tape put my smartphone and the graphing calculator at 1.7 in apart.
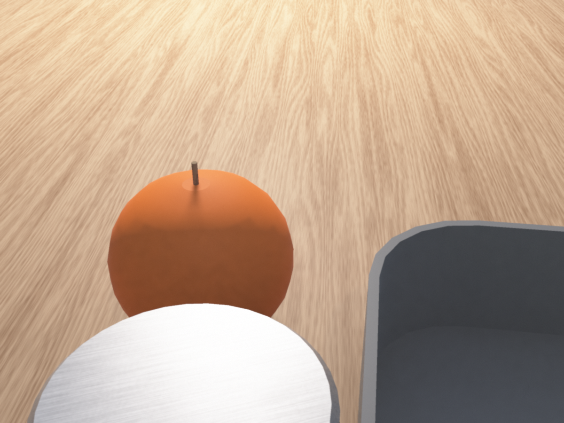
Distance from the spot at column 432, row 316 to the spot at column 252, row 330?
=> 6.4 in
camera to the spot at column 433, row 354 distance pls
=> 11.5 in
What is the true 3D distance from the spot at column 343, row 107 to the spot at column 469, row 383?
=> 12.2 in
